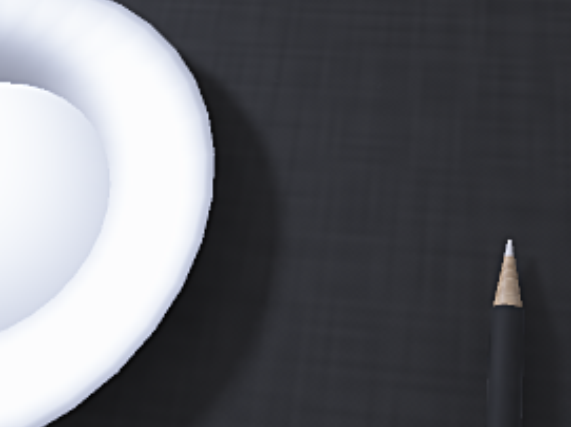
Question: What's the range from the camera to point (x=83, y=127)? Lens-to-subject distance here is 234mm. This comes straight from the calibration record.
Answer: 234mm.

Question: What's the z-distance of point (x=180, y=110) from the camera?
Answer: ~221mm.

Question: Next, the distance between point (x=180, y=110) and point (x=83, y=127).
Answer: ~36mm.

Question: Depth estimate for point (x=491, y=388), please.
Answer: ~181mm.

